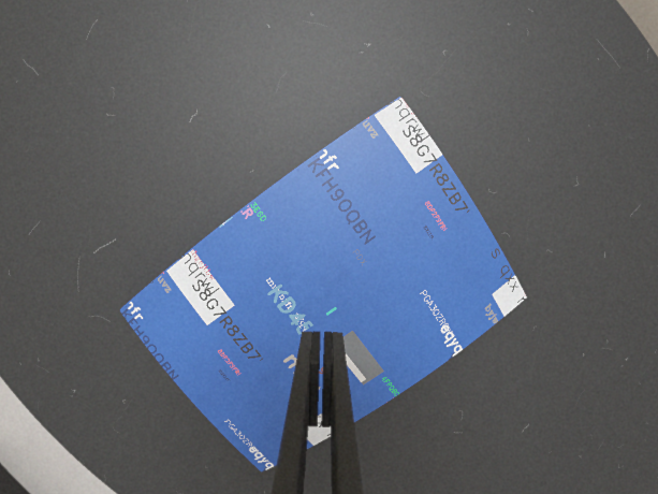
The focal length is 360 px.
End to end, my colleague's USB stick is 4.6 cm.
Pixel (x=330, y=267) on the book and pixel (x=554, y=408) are 22 cm apart.
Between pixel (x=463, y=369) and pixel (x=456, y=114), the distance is 16.6 cm.
